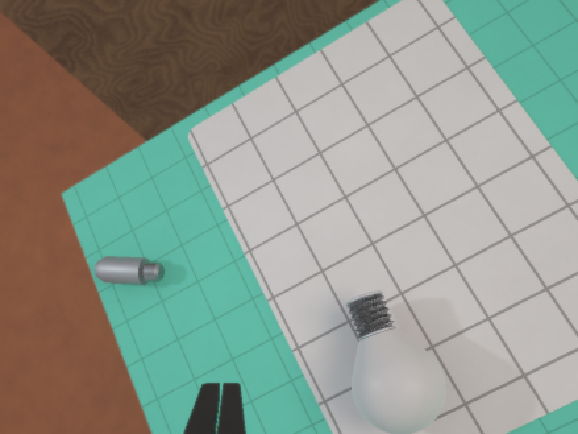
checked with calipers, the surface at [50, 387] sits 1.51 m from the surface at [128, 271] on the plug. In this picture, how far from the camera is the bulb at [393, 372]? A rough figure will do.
Roughly 0.43 m
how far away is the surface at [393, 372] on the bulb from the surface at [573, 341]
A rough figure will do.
Roughly 0.16 m
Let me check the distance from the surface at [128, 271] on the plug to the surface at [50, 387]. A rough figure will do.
1.51 m
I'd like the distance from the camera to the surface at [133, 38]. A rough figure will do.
Roughly 0.97 m
